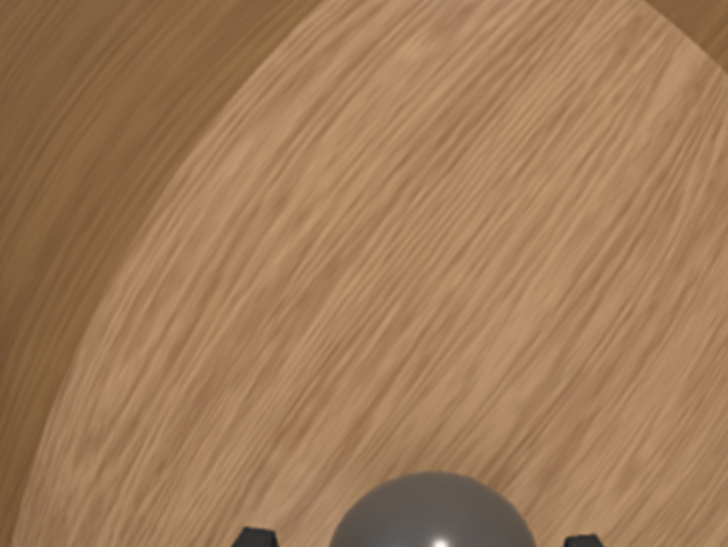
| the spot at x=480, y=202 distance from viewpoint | 15 cm. |
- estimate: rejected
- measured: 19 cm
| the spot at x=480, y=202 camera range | 19 cm. |
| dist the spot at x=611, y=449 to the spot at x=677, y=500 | 6 cm. |
